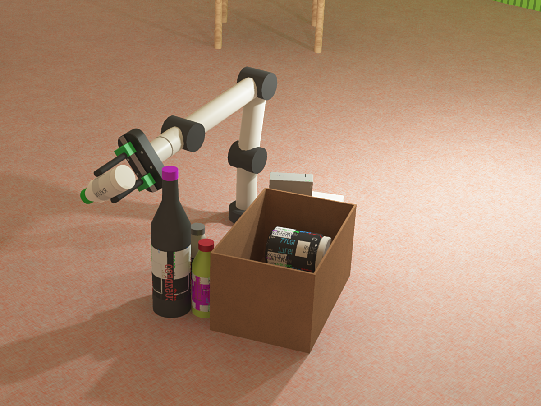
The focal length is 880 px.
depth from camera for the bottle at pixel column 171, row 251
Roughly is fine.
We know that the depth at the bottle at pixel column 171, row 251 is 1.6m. 1.6m
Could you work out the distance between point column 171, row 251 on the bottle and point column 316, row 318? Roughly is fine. 0.3m
